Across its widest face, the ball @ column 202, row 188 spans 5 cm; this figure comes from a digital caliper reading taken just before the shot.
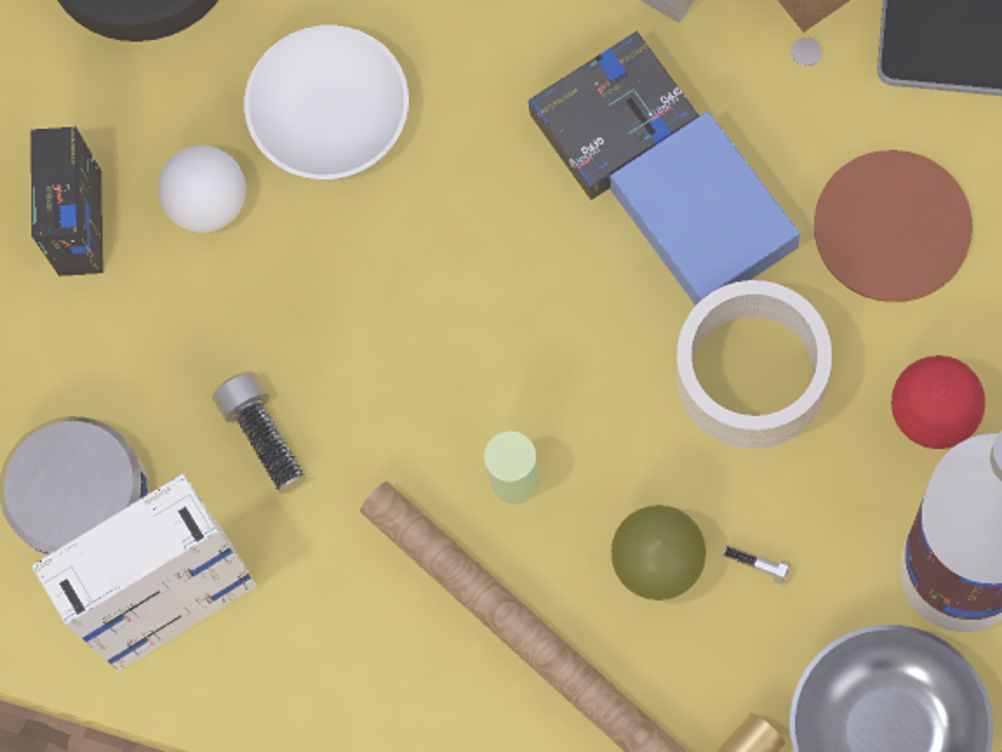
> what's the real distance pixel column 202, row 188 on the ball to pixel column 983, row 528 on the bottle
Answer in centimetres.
52 centimetres
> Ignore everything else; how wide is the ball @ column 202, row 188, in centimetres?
5 centimetres
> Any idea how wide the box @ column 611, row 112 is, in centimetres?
8 centimetres
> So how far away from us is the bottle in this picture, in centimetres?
146 centimetres
